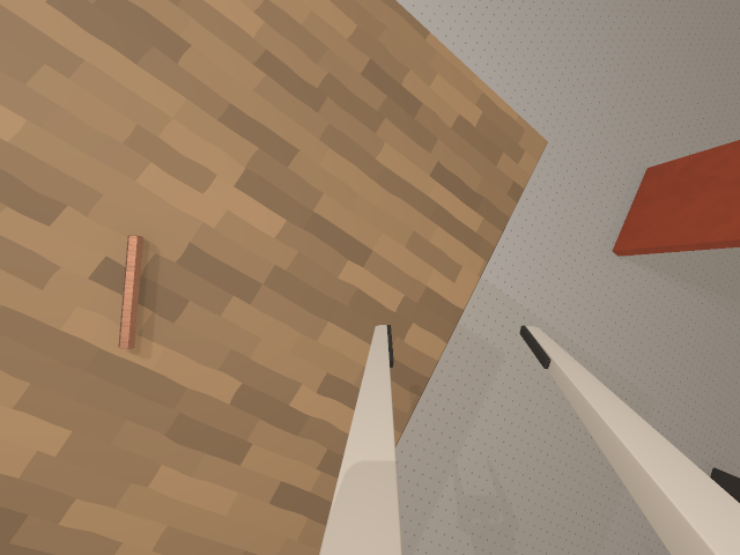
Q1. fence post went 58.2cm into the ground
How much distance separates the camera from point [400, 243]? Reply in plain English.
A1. Seen from the camera, point [400, 243] lies at a depth of 24cm.

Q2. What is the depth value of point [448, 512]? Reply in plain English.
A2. The distance from the camera to point [448, 512] is 104.4cm.

